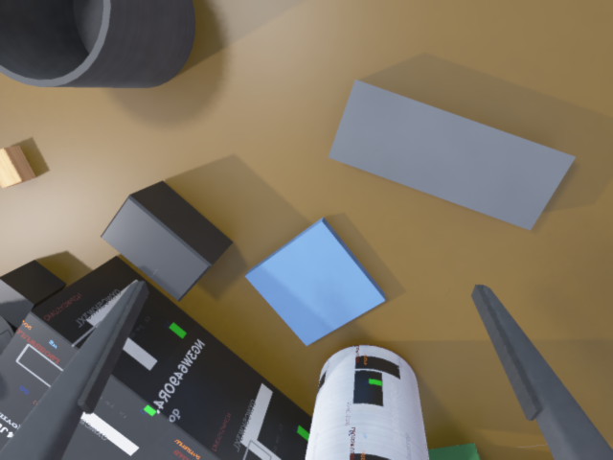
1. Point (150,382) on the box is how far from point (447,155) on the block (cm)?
22.5cm
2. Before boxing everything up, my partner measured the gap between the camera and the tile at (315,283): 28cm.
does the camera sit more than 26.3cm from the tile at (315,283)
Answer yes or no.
Yes
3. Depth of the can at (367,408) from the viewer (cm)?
23.8cm.
